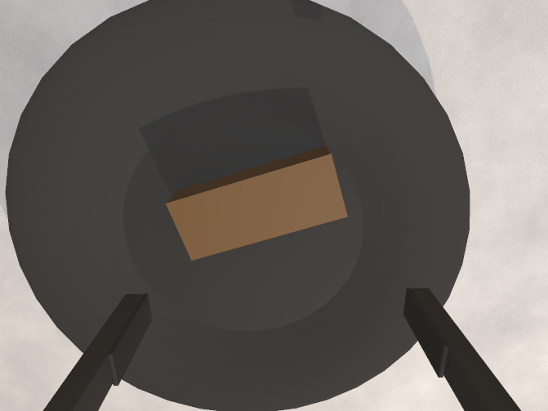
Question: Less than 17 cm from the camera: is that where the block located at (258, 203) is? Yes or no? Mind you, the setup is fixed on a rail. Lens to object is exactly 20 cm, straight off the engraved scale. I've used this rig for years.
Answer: no

